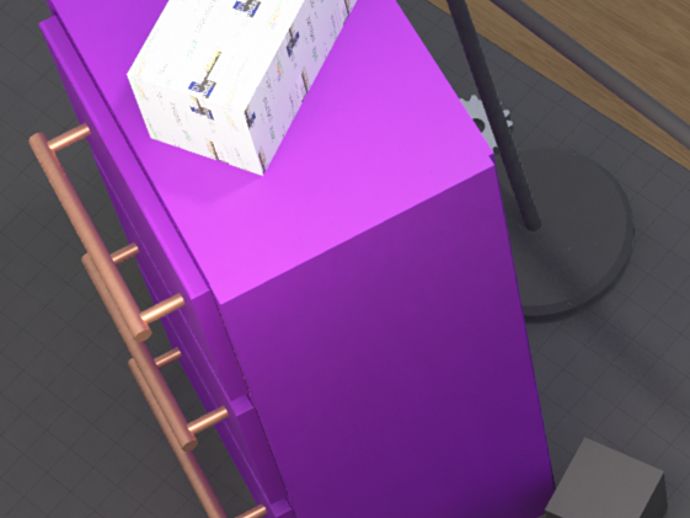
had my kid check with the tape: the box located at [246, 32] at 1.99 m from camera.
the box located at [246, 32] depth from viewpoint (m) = 1.99
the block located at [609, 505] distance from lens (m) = 2.41
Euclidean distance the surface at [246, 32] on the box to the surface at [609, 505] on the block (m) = 0.62
